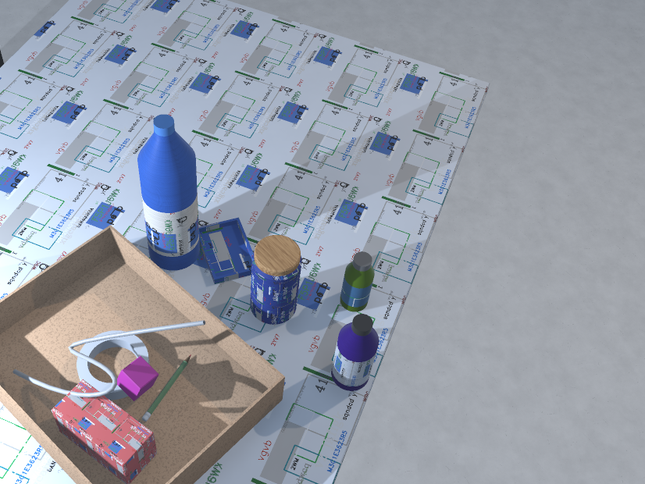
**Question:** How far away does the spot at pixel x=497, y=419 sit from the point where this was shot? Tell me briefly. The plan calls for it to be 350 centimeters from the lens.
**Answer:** Somewhere near 227.9 centimeters.

